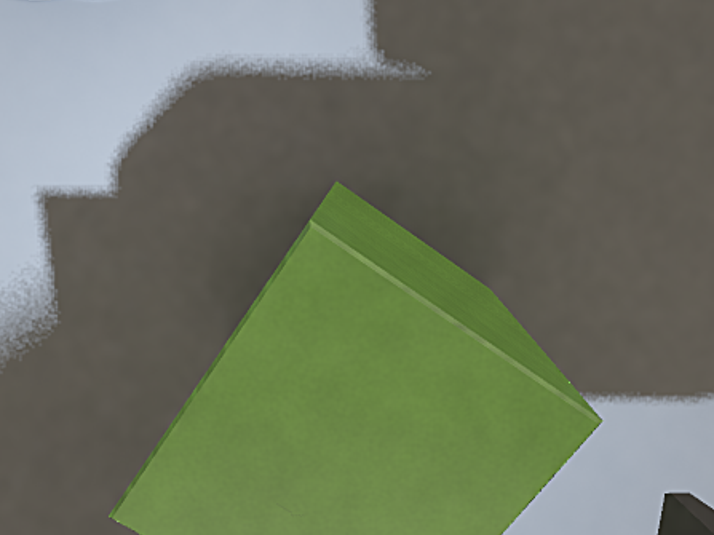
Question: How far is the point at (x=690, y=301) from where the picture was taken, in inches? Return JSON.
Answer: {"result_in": 4.9}

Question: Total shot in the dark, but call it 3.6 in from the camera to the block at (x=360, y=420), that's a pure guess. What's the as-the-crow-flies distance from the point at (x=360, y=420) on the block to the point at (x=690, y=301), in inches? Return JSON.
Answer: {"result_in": 3.8}

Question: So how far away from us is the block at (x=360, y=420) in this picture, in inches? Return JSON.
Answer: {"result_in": 2.5}

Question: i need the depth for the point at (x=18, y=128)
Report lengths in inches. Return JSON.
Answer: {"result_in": 4.6}

